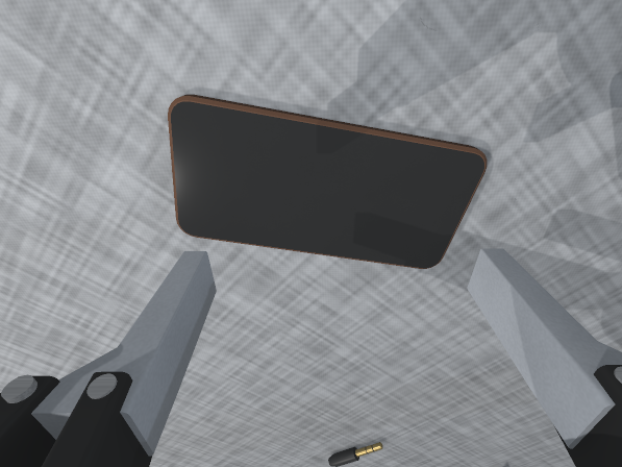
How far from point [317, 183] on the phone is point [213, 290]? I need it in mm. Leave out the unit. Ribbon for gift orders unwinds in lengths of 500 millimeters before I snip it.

77

